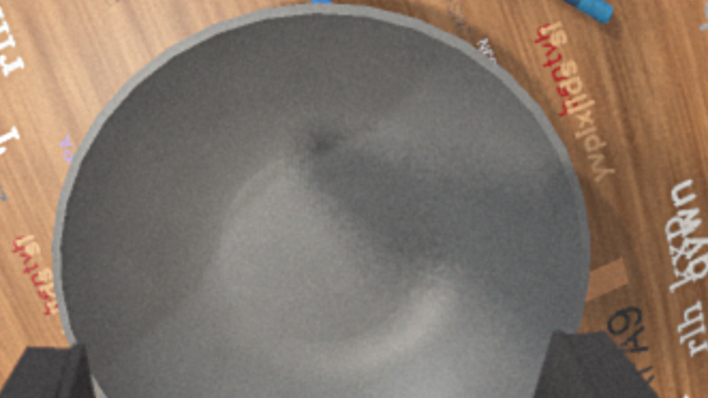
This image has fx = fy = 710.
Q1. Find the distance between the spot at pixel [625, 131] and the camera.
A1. 25.2 centimetres

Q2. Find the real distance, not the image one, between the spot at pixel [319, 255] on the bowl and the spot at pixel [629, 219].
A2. 11.9 centimetres

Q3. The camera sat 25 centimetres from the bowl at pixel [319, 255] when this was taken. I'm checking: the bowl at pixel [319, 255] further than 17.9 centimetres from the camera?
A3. yes

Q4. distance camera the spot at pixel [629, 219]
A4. 25.7 centimetres

